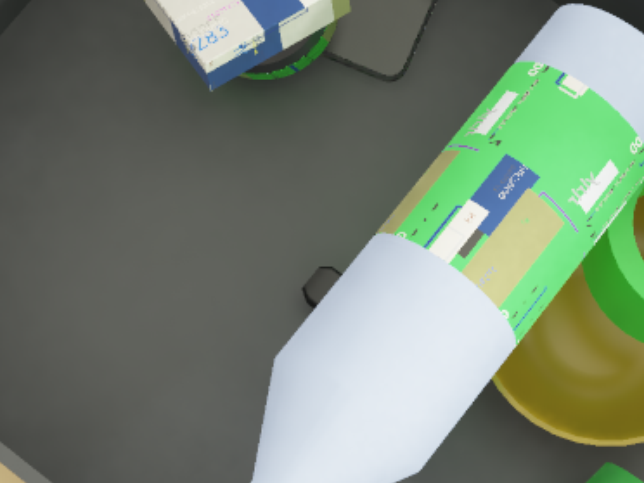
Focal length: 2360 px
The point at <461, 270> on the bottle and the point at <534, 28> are 261 mm apart.
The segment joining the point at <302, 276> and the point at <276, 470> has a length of 216 mm.
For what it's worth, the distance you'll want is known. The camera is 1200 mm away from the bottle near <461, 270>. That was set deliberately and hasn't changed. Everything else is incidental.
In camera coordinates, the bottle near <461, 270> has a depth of 1200 mm.
